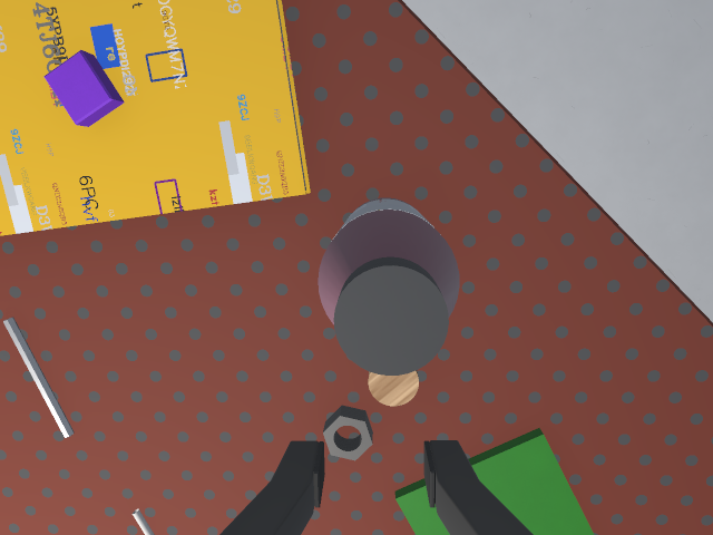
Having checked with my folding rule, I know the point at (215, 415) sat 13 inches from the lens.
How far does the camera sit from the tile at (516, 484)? 12.6 inches
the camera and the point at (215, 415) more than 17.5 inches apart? no
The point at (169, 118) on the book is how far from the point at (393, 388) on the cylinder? 7.9 inches
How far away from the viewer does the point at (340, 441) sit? 12.7 inches
